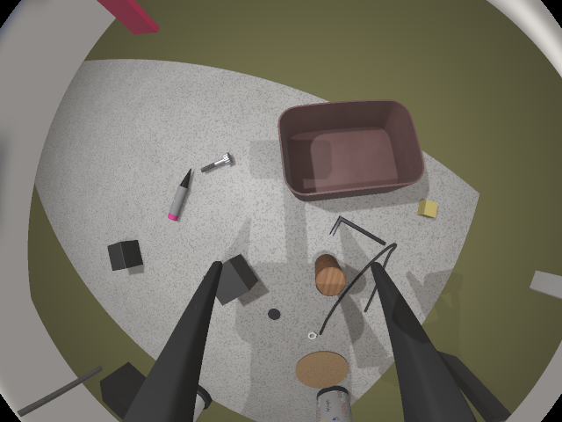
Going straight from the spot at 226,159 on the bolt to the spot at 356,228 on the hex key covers 221 millimetres.
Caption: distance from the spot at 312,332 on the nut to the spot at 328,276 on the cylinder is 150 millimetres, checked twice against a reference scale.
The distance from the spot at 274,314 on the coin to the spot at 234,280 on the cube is 100 millimetres.
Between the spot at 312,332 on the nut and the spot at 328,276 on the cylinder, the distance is 150 millimetres.
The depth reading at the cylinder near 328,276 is 219 millimetres.
